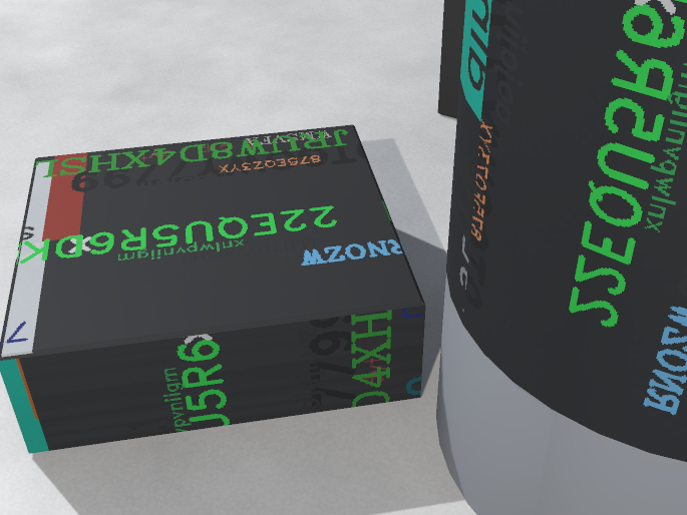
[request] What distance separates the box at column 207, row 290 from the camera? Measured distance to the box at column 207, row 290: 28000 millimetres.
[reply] 28000 millimetres can't be right. It looks like about 179 millimetres.
